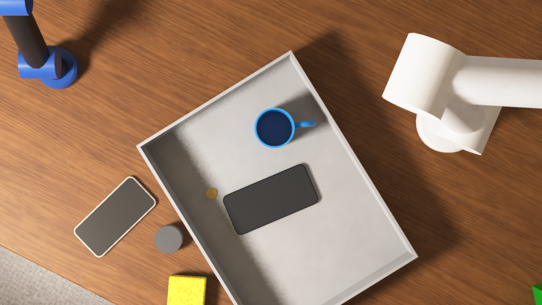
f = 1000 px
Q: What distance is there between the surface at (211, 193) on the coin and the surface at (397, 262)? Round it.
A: approximately 1 ft
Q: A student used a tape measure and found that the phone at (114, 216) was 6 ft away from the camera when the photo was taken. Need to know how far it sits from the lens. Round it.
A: 6 ft
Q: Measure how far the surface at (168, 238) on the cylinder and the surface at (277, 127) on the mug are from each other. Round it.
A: approximately 1 ft
